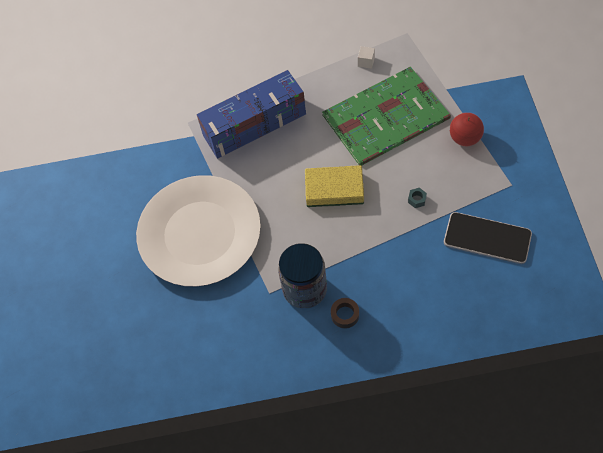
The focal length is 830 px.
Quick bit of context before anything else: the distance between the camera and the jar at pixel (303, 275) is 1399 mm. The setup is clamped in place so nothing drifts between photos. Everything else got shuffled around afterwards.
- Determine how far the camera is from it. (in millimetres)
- That's 1399 mm.
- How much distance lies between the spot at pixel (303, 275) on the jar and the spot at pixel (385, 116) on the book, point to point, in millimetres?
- Straight line: 436 mm.
